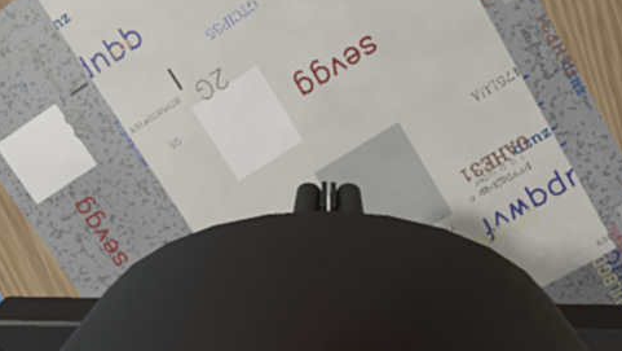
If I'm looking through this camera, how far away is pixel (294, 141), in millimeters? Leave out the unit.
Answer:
175
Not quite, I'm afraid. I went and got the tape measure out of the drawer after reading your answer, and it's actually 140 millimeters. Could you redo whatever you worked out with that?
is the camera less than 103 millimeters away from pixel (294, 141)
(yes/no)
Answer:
No.
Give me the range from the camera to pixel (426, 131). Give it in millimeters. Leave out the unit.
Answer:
133
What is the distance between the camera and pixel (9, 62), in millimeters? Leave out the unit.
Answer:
147
